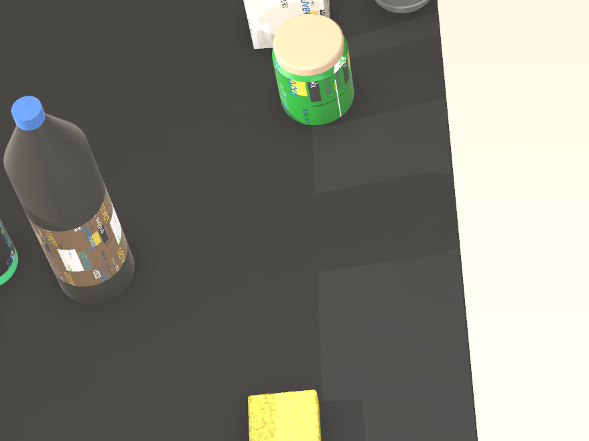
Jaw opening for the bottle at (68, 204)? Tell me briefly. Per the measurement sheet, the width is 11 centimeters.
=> The bottle at (68, 204) has a width of 11 centimeters.
